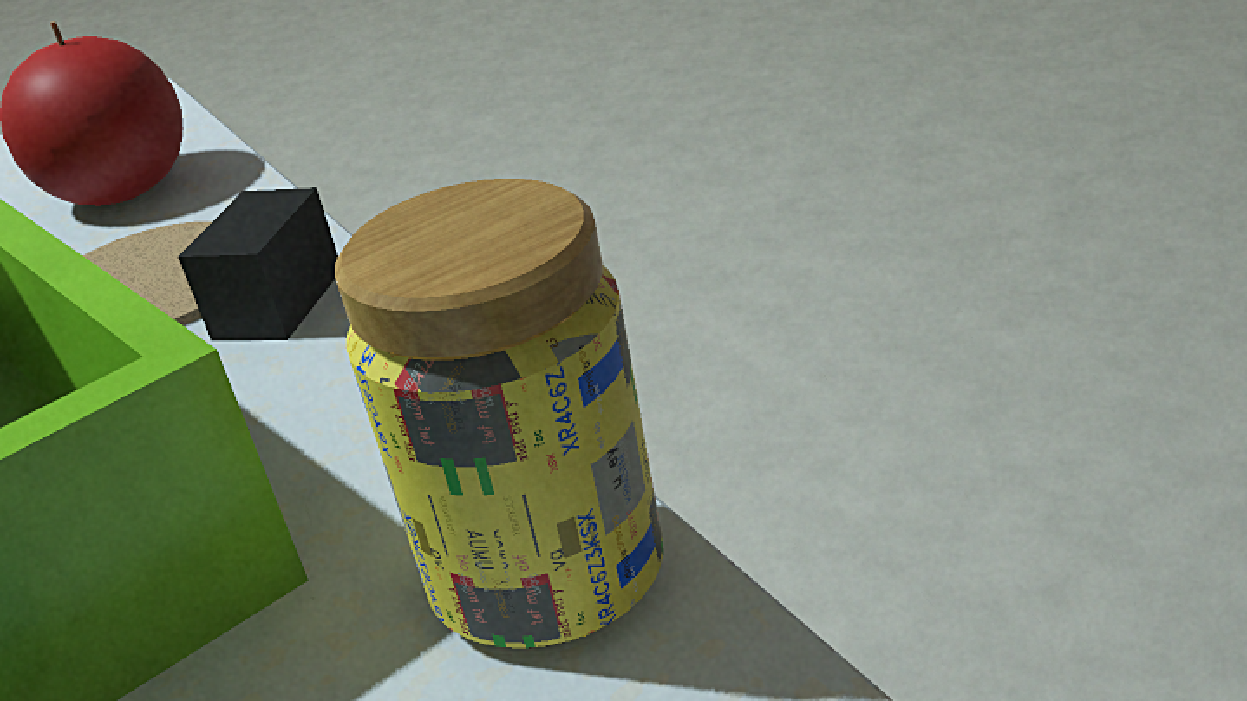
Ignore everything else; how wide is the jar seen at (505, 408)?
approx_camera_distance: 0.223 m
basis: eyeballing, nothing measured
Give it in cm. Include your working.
Depth ≈ 28.6 cm
Edge pixels: (382, 454), (631, 373)
Apparent span = √((631 - 382)² + (454 - 373)²) = 262 px
Focal length ≈ 1290 px
Physical span = depth × apparent span / focal length = 28.6 × 262 / 1290 = 5.8 cm
